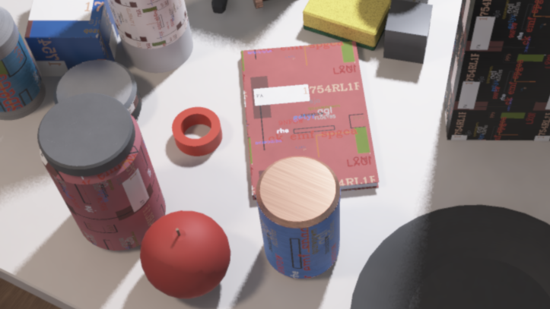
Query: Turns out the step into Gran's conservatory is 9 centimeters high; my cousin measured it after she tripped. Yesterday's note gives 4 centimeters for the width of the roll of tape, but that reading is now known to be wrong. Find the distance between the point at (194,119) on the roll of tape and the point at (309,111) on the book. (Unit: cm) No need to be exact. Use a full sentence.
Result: The direct distance between the point at (194,119) on the roll of tape and the point at (309,111) on the book works out to 12 centimeters.
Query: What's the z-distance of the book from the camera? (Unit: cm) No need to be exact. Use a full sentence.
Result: The book sits 89 centimeters from the camera.
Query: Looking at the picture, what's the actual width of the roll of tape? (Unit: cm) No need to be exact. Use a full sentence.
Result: The span of the roll of tape from edge to edge is 5 centimeters.
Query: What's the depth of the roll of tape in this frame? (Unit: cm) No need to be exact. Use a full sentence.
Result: The depth of the roll of tape is 89 centimeters.
